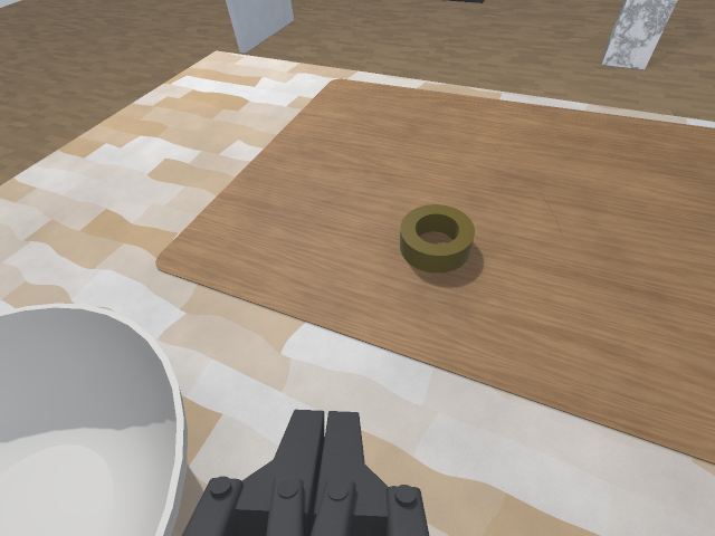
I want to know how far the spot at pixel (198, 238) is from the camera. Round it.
0.33 m
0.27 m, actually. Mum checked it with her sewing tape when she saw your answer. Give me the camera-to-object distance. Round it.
0.27 m
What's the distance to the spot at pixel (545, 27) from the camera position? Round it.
1.95 m
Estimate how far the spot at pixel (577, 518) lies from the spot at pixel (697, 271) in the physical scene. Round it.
0.16 m
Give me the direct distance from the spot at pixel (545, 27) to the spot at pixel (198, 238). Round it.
2.3 m
